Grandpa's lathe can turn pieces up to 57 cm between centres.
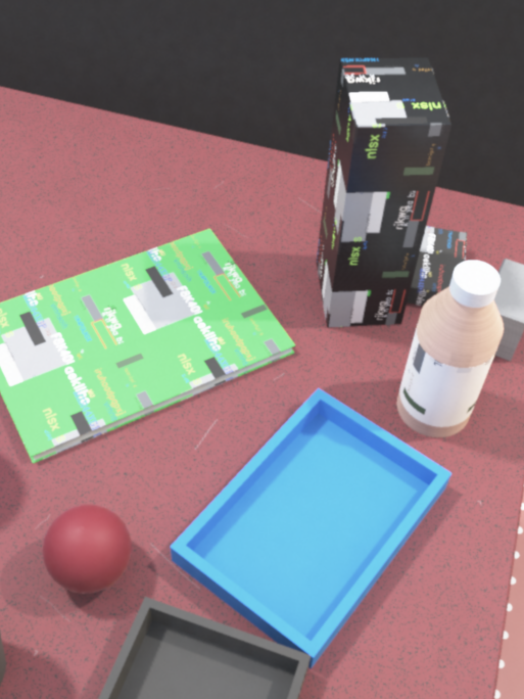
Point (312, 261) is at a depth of 76.8 cm.
